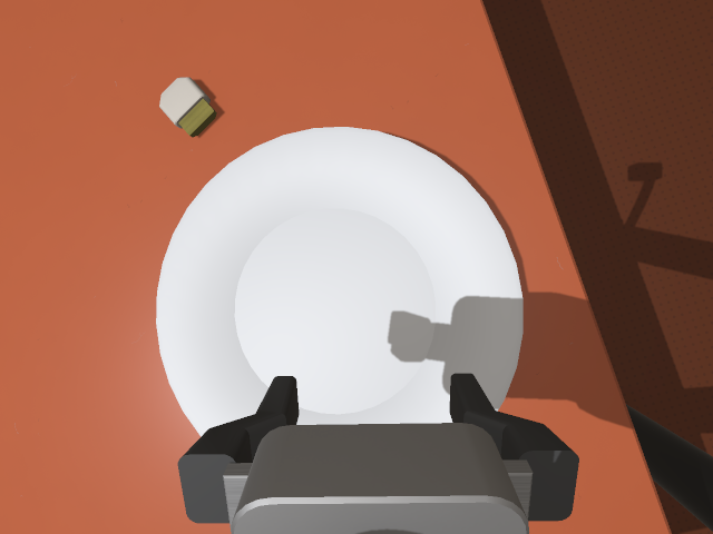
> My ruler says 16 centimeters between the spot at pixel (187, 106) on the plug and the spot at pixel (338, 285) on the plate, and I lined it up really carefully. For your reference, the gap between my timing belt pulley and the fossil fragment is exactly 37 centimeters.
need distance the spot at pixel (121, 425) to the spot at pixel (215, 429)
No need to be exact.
I get 21 centimeters.
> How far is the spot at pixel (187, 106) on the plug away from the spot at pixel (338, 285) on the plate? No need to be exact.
Based on your figure, 16 centimeters.
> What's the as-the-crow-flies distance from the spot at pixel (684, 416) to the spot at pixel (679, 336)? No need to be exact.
It comes to 19 centimeters.
